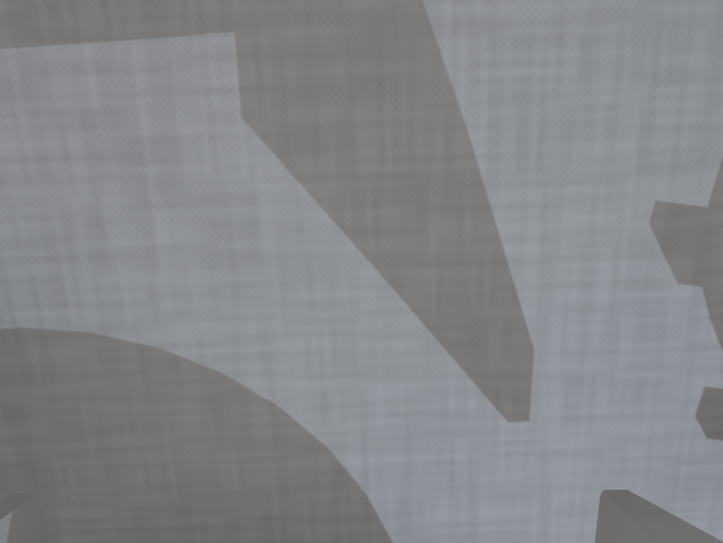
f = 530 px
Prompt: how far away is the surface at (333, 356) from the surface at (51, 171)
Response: 0.06m

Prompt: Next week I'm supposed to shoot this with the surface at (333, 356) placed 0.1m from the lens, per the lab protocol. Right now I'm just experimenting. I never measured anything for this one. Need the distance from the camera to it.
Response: 0.103m

